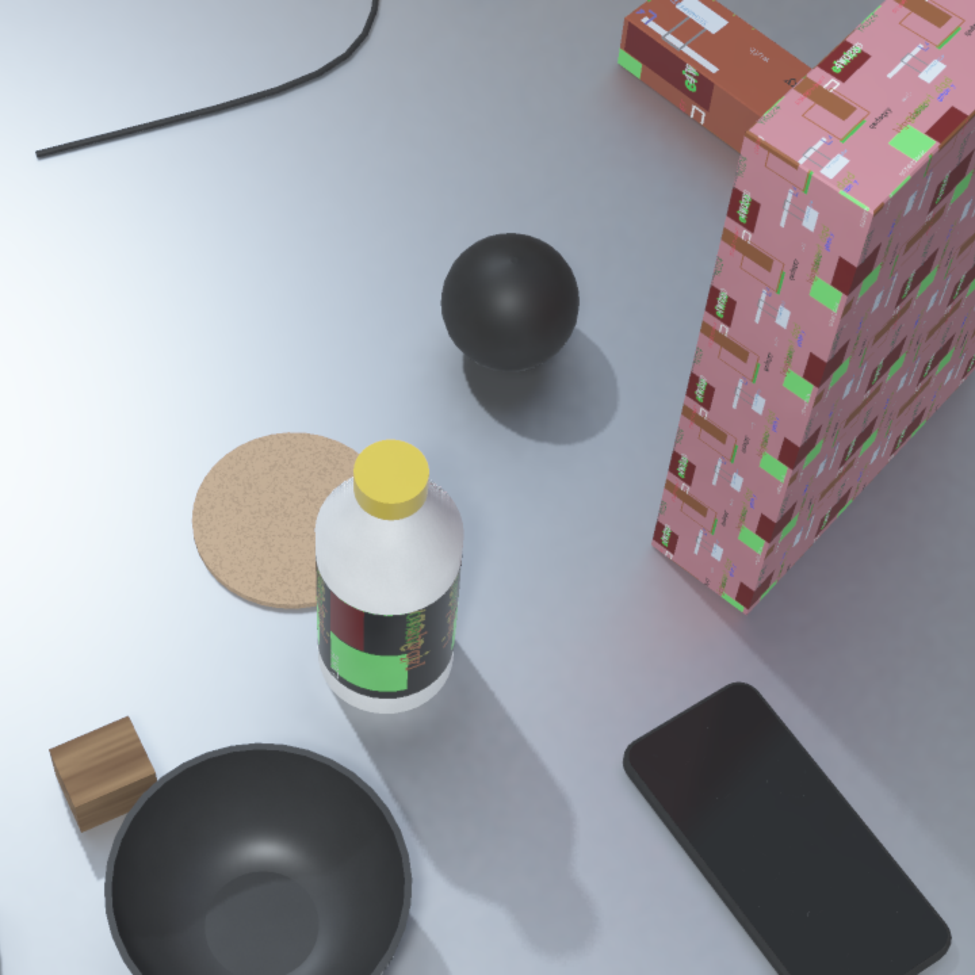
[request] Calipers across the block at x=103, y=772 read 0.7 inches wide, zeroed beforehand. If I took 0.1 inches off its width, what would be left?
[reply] 0.6 inches
